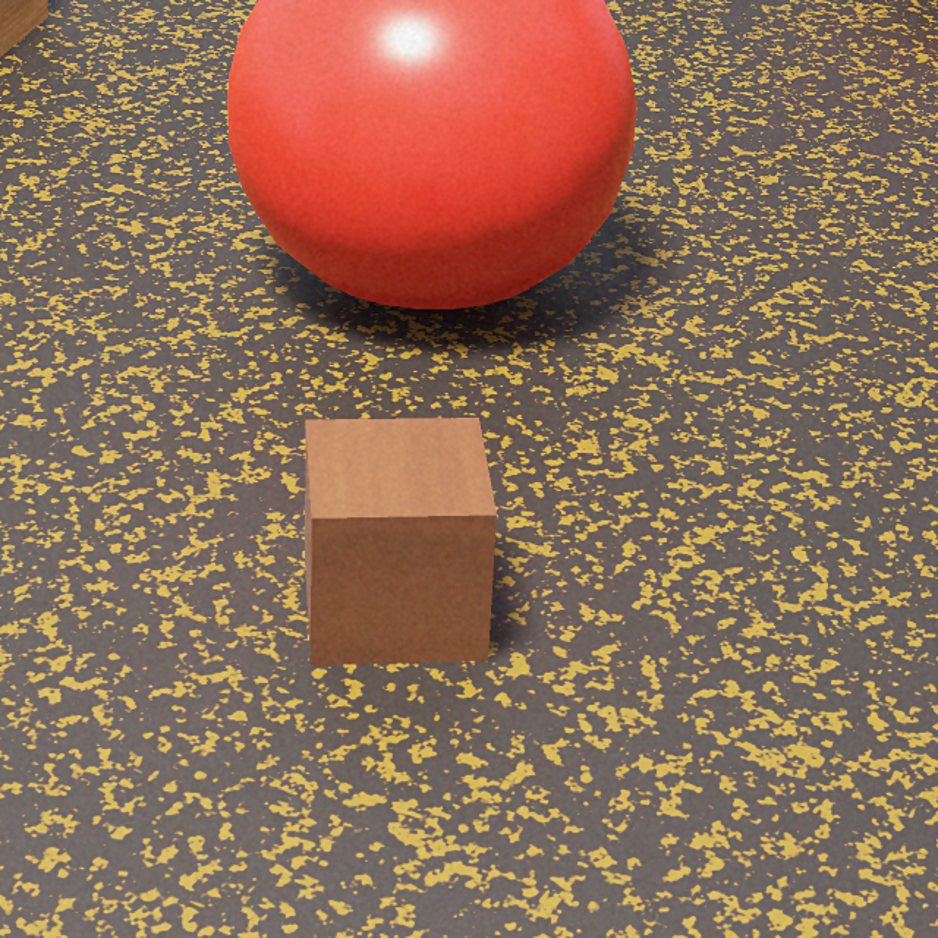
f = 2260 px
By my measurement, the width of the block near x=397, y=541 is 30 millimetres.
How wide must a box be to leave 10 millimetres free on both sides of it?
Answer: 50 millimetres
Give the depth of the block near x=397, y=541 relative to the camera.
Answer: Roughly 358 millimetres
